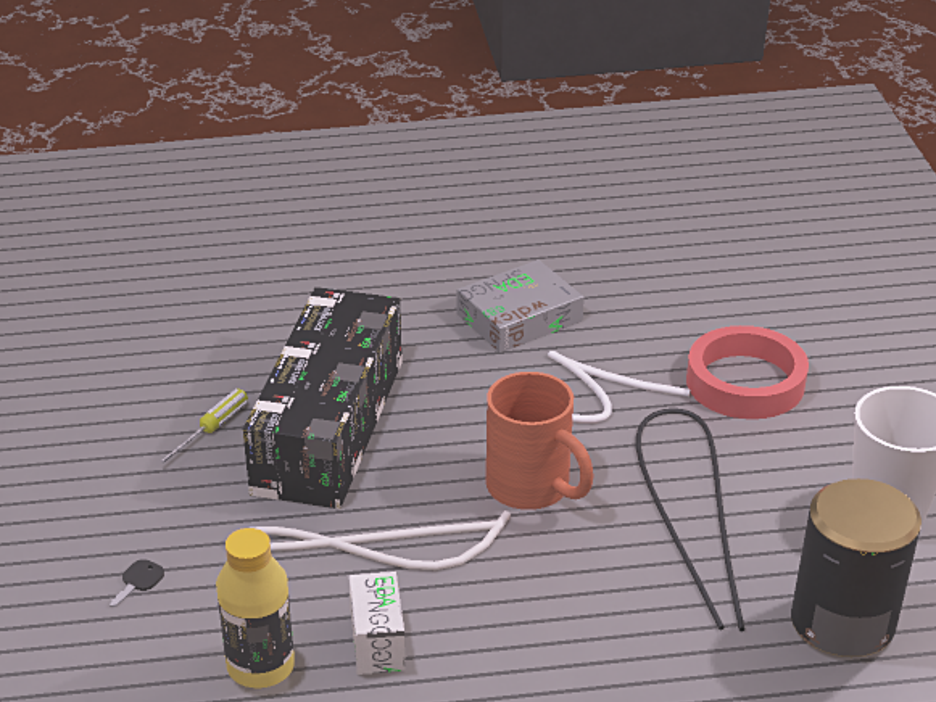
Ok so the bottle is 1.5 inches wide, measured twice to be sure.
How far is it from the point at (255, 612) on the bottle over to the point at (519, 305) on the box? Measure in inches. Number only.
15
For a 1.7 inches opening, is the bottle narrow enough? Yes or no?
yes
